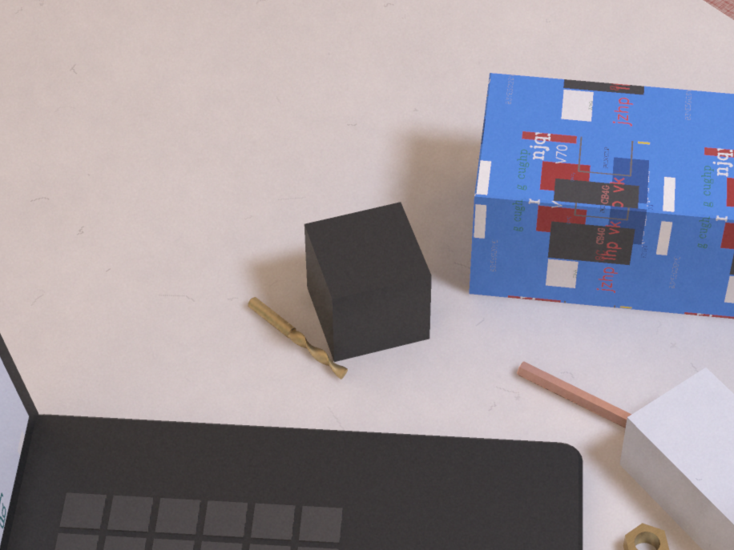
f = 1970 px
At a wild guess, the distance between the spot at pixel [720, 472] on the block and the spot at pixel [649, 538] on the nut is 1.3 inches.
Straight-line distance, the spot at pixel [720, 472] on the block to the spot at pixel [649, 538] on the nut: 1.6 inches.
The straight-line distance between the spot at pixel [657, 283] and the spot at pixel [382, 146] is 6.2 inches.
